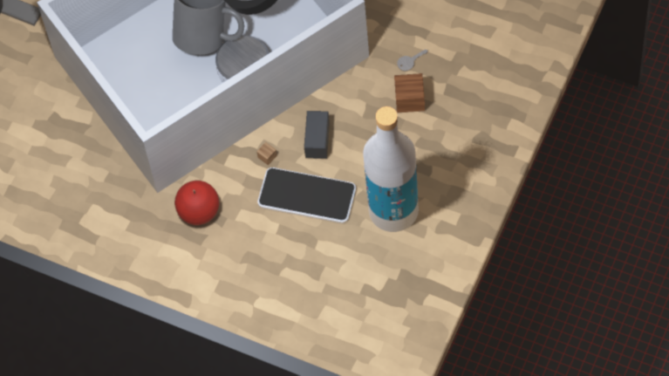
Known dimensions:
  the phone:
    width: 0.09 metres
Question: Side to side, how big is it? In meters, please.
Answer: 0.09 metres

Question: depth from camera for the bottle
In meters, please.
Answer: about 4.53 metres

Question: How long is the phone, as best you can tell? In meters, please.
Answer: about 0.19 metres

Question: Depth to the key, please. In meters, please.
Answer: about 4.93 metres

